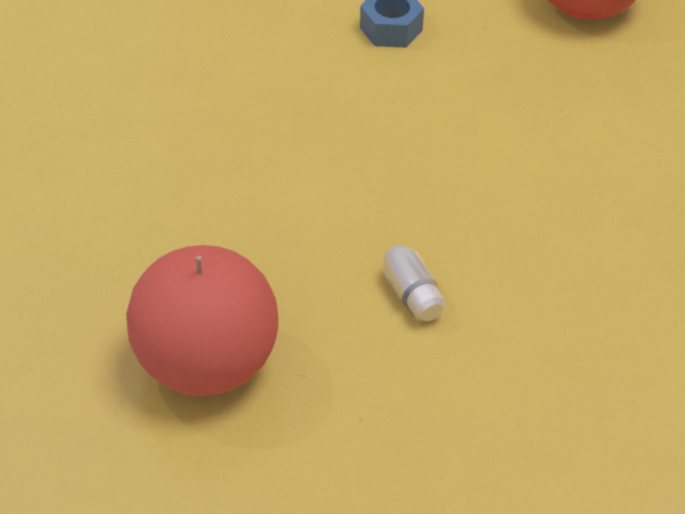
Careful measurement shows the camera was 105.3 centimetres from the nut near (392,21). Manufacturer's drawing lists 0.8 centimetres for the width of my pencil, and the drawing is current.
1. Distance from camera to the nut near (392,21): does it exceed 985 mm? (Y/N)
Y
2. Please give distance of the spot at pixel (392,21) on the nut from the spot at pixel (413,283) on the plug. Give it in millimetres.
225
